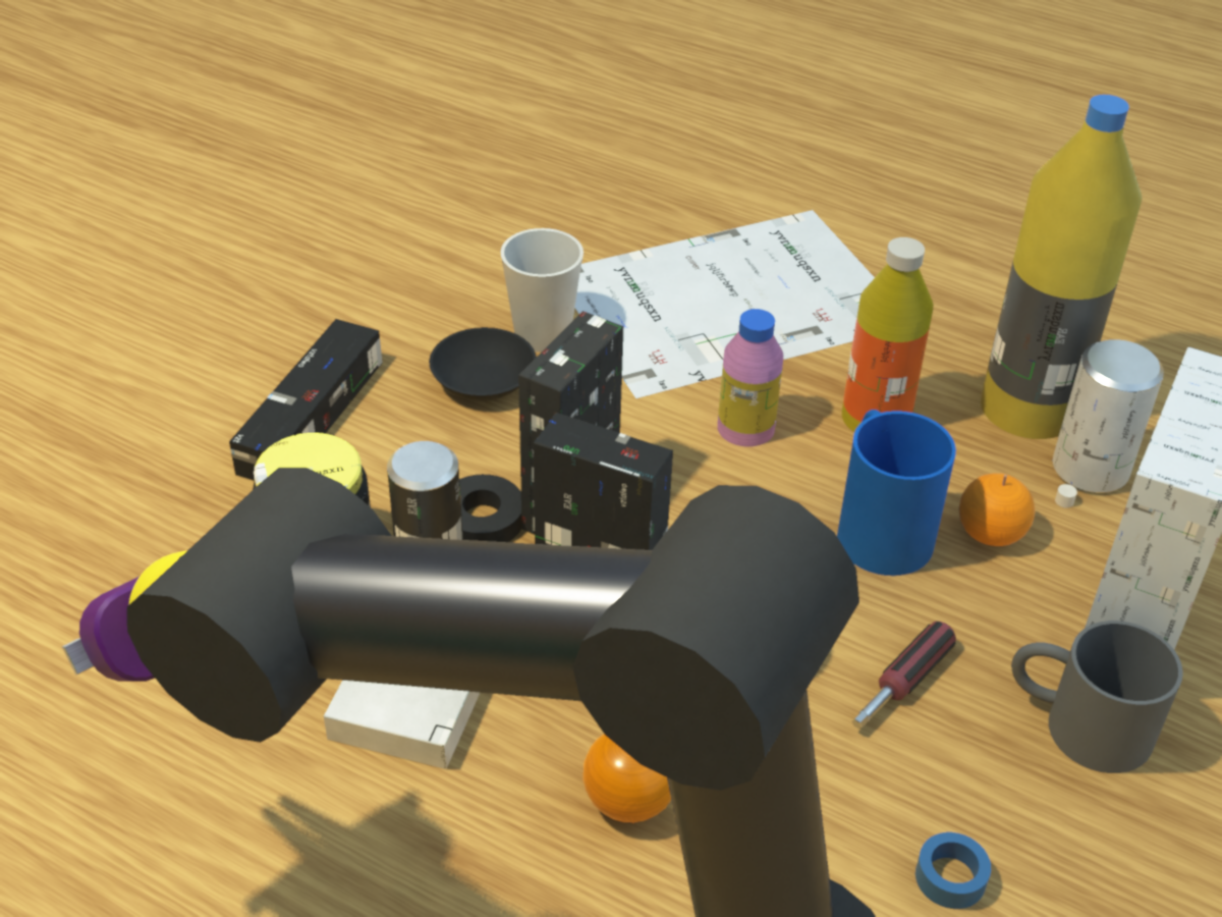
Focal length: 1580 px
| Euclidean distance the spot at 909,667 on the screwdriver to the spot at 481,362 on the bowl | 509mm |
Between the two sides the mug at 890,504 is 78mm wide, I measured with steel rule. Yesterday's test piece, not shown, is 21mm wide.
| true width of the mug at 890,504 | 78mm |
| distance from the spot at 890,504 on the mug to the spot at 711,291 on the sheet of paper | 402mm |
